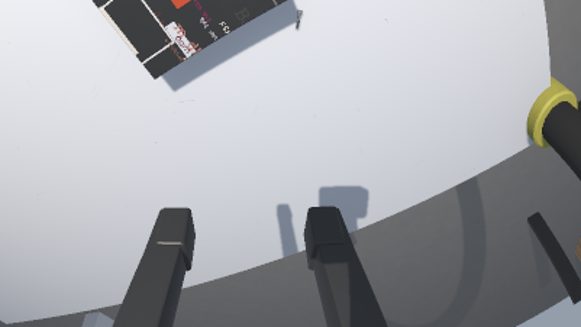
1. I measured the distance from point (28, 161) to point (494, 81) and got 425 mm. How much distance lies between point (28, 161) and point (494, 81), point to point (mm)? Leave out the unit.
425
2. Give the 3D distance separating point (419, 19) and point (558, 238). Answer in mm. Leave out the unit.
1909
